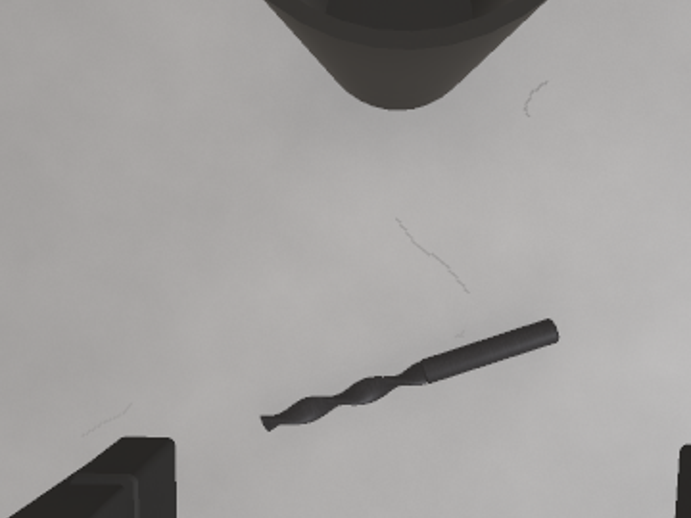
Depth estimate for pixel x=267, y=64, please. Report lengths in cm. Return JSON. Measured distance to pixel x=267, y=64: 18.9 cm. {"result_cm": 18.9}
